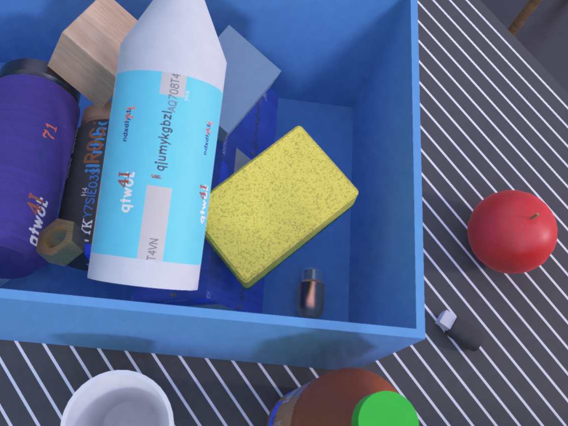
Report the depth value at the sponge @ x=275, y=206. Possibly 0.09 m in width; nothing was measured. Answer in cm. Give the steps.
True size ≈ 6.9 cm
Opposite edges: (243, 166), (305, 244)
Apparent size = √((305 − 243)² + (244 − 166)²) = 100 px
Focal length ≈ 610 px
Distance = focal length × true size / apparent size = 610 × 6.9 / 100 = 42.1 cm
